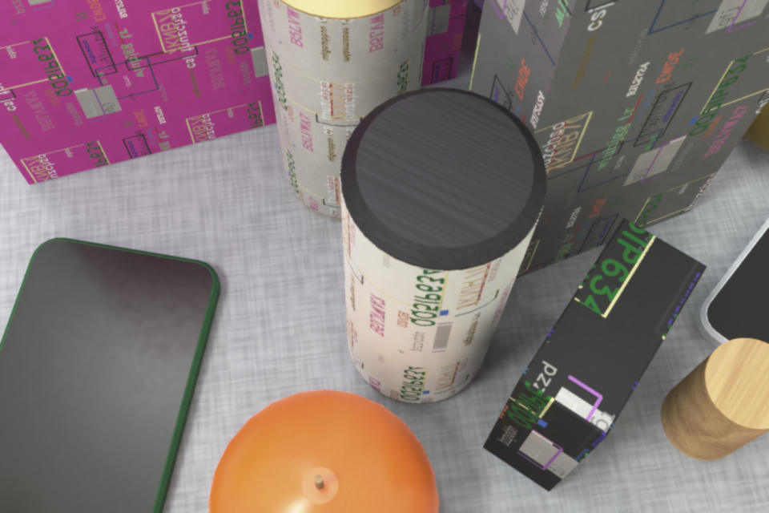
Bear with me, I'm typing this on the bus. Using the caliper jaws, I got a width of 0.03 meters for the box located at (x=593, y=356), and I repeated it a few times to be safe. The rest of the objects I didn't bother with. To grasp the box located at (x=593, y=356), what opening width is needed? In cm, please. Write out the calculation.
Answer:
Actual size = 3.0 cm (your figure)
No estimate is needed, so the answer is 3.0 cm.
